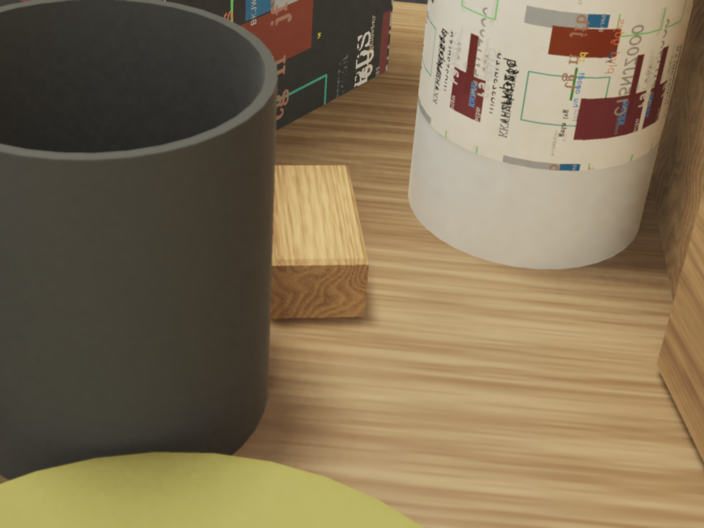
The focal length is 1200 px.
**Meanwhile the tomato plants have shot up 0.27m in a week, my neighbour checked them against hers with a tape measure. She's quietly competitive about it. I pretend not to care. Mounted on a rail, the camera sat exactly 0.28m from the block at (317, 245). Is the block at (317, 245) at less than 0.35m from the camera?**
yes

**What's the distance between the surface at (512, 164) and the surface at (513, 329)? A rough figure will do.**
around 0.04m

